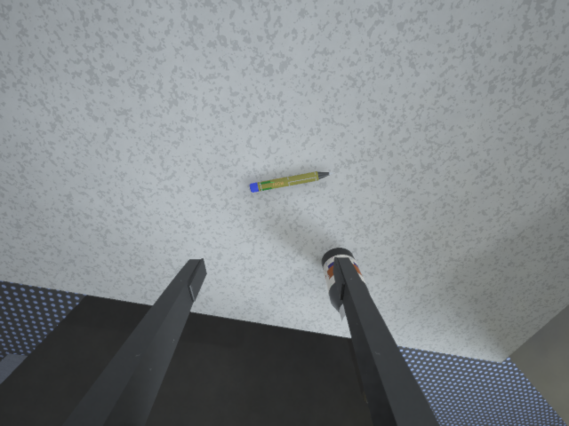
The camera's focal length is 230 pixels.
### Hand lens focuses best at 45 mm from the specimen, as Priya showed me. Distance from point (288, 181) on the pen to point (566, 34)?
270 mm

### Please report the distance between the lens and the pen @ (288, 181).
246 mm

